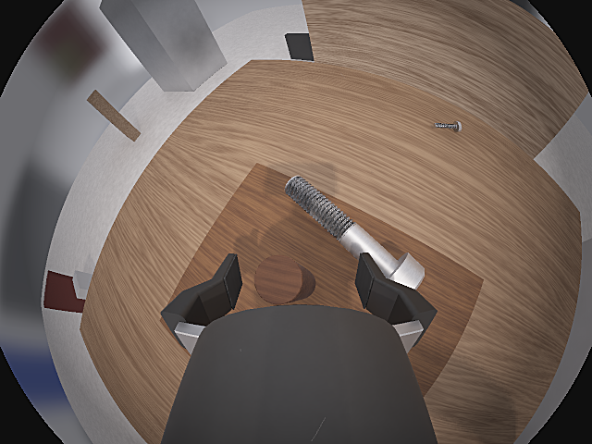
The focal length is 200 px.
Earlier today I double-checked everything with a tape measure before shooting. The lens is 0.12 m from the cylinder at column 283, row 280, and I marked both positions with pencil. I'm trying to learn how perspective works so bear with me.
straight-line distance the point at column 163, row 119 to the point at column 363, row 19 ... 2.38 m
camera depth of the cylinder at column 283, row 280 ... 0.12 m
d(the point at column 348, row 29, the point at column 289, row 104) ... 0.48 m
